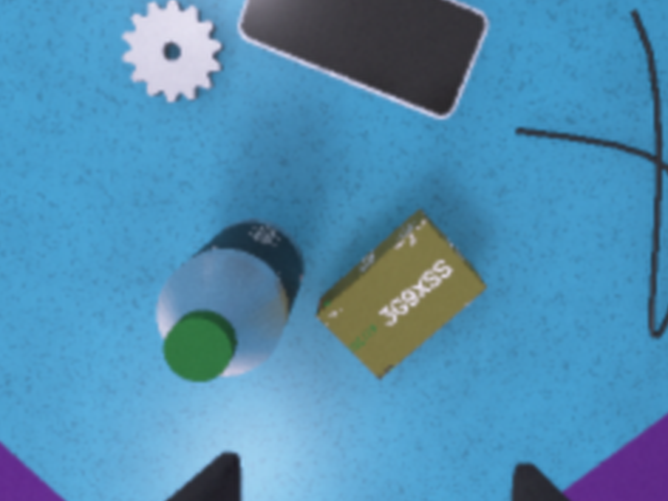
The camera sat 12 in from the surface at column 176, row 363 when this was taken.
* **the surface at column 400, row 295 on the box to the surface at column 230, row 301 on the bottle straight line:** 5 in
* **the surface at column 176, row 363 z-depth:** 12 in
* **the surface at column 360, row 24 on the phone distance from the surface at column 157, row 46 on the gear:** 4.9 in
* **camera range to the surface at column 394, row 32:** 16.2 in
